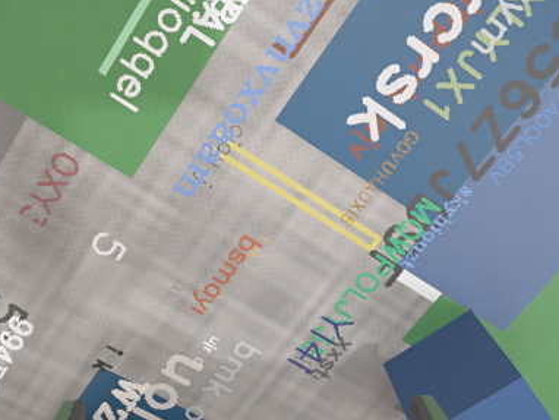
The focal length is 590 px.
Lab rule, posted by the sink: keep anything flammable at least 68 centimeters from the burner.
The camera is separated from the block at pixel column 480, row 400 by 15.3 centimeters.
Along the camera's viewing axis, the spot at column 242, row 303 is 17 centimeters out.
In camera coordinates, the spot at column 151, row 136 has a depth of 14.9 centimeters.
